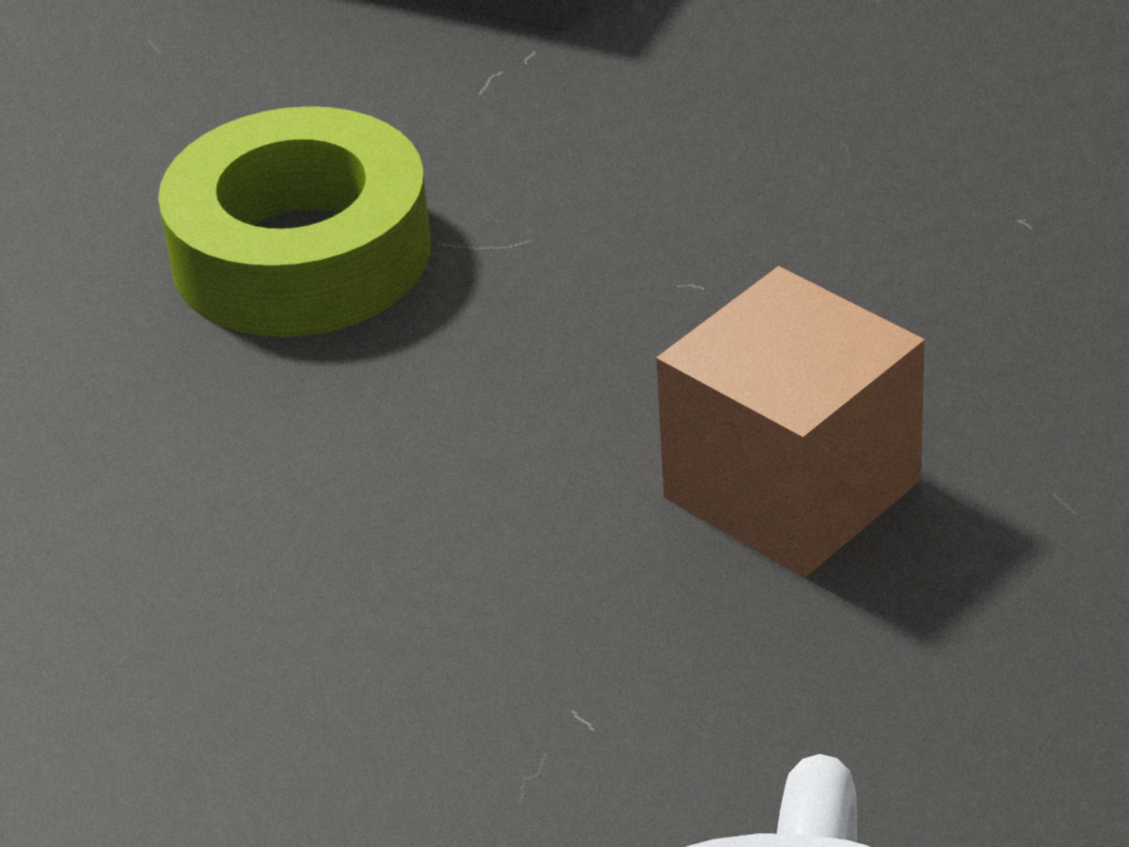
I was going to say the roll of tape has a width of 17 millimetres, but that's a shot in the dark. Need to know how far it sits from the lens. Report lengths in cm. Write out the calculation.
Physical size: about 5.5 cm
Edge pixels: (167, 243), (425, 200)
Size in pixels = sqrt((425 - 167)^2 + (243 - 200)^2) = 262 px
Focal length: about 2970 px
Distance from the camera = focal length * physical size / size in pixels = 2970 * 5.5 / 262 = 62.3 cm
